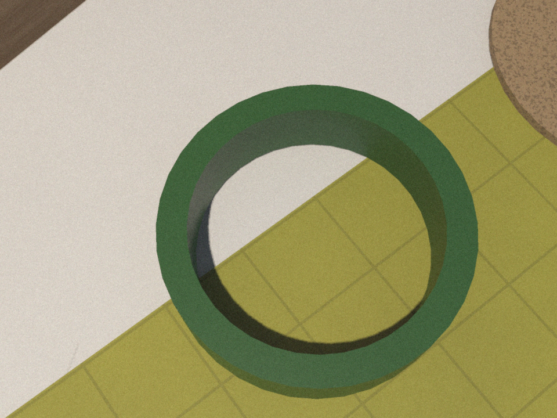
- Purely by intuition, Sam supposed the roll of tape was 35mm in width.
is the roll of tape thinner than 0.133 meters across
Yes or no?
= Yes.
